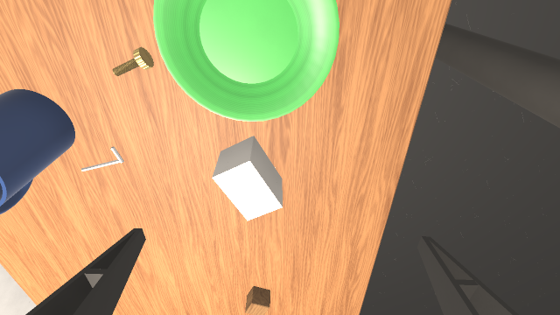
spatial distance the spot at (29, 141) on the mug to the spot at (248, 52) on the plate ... 213 millimetres
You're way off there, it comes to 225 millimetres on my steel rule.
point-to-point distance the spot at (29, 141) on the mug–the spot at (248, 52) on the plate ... 225 millimetres
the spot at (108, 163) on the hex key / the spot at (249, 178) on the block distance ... 188 millimetres
